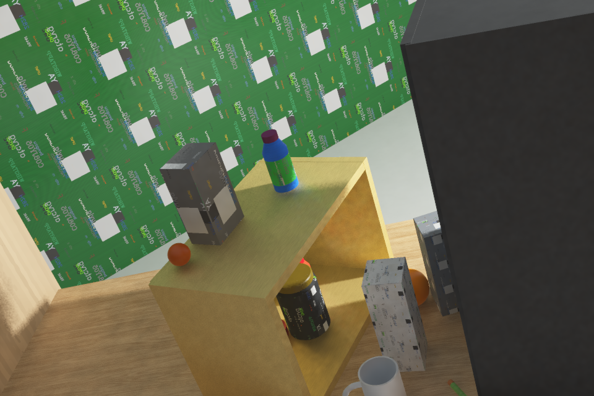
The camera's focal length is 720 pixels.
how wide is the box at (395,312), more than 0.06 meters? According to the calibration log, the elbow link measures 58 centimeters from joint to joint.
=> yes
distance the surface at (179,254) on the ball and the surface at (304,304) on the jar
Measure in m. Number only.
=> 0.27
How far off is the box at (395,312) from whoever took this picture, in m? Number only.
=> 1.21
